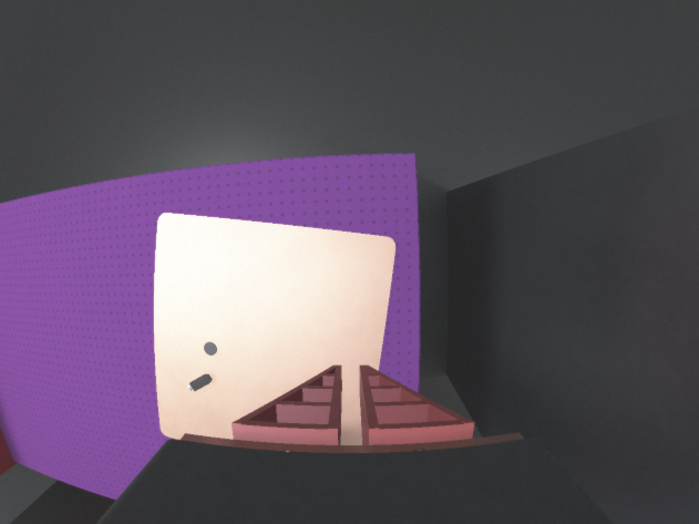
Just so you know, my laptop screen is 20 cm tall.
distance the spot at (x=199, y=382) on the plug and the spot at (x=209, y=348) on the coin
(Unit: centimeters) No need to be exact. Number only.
6

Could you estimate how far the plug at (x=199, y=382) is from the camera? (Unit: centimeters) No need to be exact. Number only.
48

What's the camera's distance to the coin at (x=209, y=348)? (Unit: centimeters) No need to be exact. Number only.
48

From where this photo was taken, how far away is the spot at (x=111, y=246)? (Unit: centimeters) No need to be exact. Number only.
47

